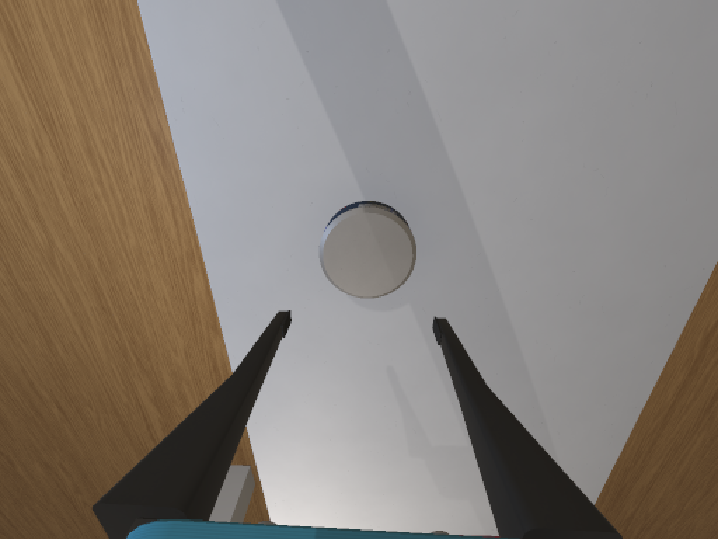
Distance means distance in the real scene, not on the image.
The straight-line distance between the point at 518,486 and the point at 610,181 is 11.2 inches.
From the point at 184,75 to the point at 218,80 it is 1 inch.
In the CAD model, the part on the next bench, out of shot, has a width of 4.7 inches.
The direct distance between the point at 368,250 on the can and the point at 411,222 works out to 2.2 inches.
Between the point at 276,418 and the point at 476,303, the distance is 11.5 inches.
